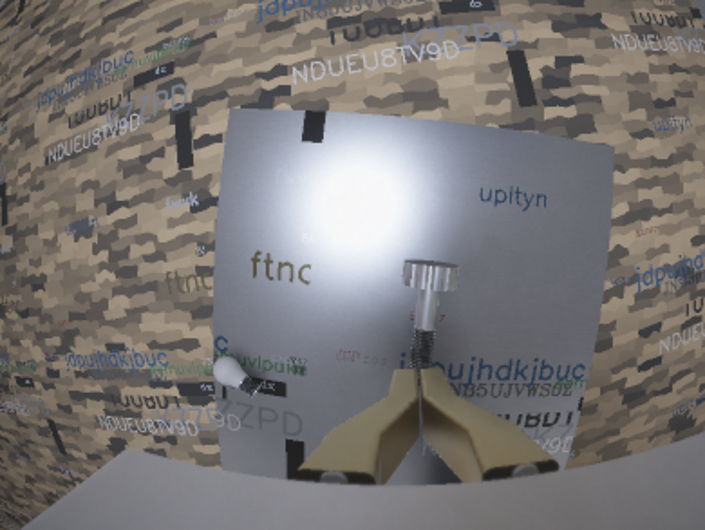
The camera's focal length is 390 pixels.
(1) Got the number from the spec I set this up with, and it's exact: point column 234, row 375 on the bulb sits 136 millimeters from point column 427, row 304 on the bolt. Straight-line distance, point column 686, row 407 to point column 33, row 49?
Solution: about 707 millimeters
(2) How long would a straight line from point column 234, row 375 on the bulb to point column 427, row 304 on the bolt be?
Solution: 136 millimeters
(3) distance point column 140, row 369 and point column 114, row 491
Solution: about 278 millimeters
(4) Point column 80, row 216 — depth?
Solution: about 268 millimeters
